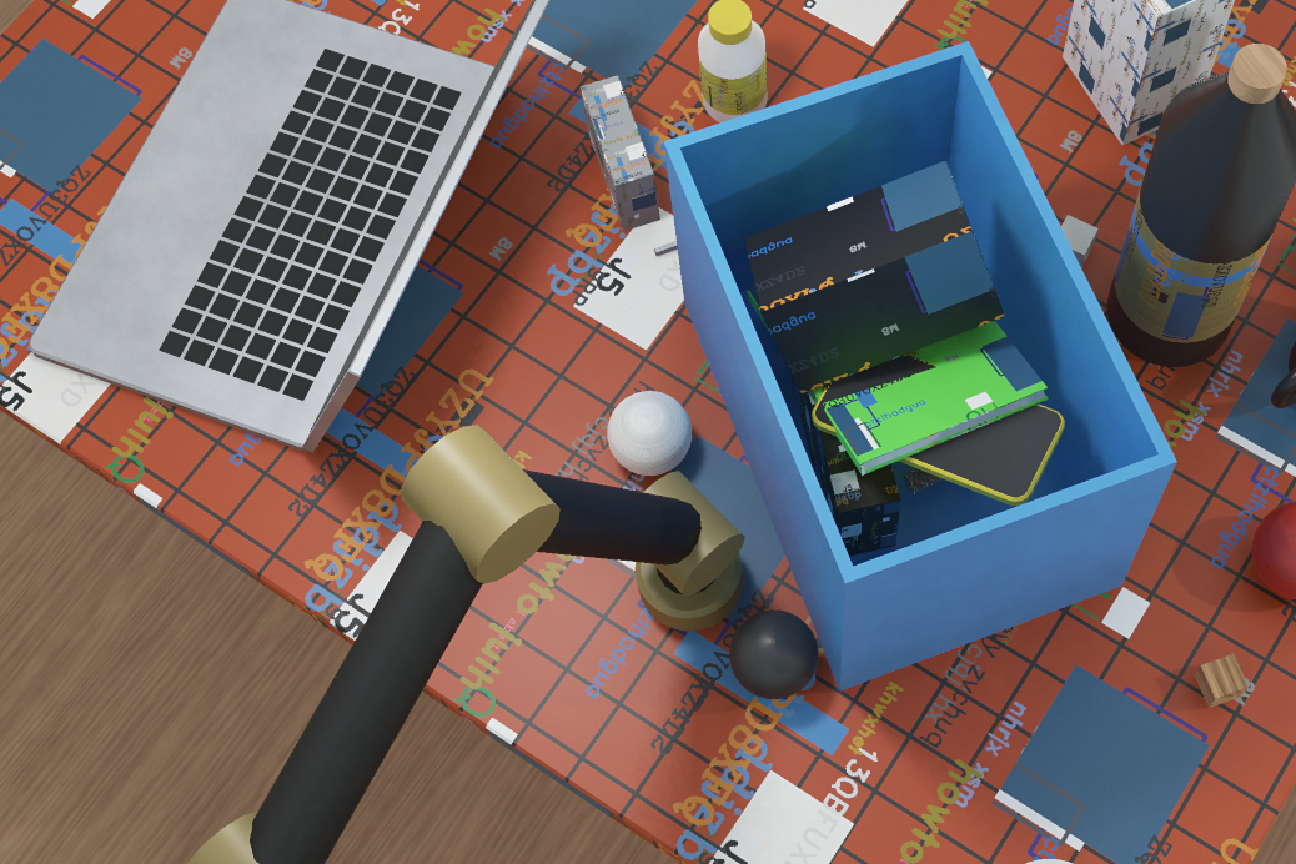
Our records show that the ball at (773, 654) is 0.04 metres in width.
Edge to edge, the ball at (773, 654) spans 0.04 metres.
